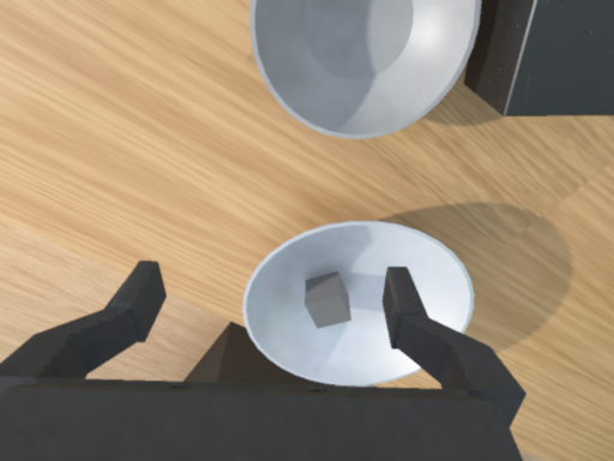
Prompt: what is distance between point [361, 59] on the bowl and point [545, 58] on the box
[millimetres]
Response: 104

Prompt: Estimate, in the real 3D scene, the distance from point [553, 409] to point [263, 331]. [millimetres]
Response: 375

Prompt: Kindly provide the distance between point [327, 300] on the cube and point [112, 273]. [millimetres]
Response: 1361

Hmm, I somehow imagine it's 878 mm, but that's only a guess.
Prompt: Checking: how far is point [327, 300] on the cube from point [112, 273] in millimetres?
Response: 1361

